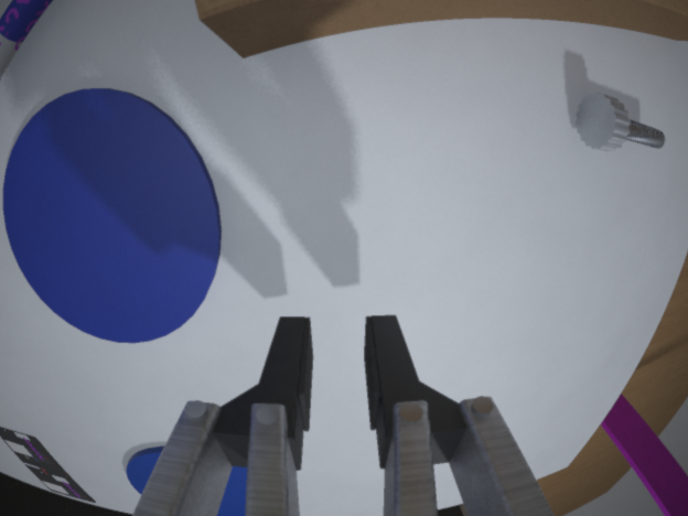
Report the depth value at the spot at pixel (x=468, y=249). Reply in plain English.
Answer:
That's 107 mm.
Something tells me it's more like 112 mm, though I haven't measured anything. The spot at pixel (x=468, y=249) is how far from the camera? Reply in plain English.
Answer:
Approximately 107 mm.
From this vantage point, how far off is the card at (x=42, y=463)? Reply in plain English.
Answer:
Estimated at 139 mm.
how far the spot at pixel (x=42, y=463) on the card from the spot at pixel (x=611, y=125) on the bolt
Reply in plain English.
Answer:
They're about 354 mm apart.
